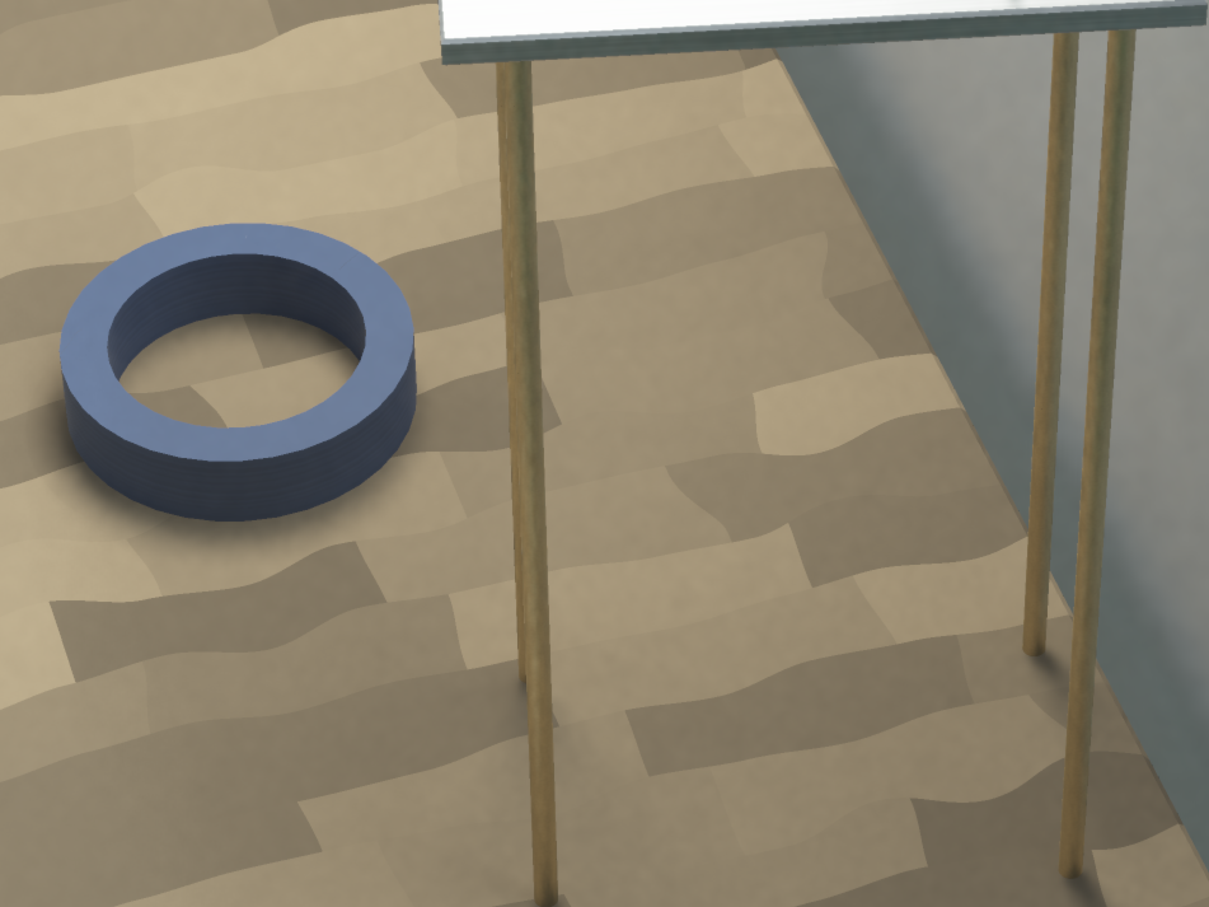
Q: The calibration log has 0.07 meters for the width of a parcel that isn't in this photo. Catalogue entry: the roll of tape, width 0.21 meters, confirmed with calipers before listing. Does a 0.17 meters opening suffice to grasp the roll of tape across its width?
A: nope
